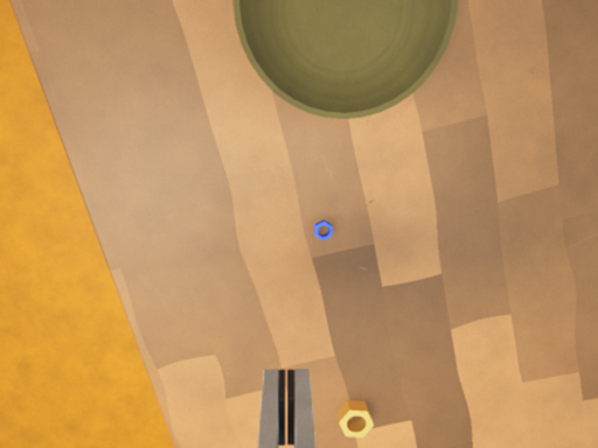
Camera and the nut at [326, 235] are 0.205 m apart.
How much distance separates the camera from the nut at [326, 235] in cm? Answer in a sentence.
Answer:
The nut at [326, 235] has a depth from the camera of 20.5 cm.
